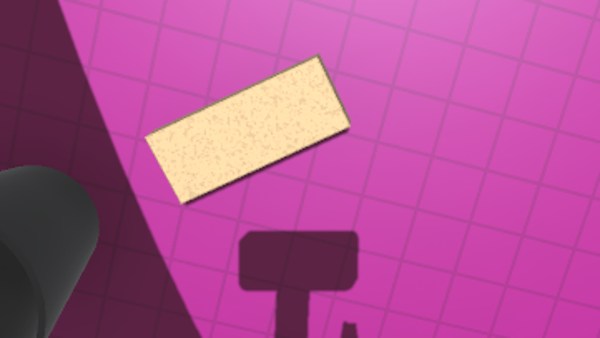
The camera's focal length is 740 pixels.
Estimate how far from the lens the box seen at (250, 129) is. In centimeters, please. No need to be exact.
The z-distance from the camera to the box seen at (250, 129) is 37 cm.
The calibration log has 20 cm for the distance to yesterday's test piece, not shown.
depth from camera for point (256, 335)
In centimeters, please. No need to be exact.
Point (256, 335) is at a depth of 42 cm.
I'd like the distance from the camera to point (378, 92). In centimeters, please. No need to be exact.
Point (378, 92) is at a depth of 38 cm.
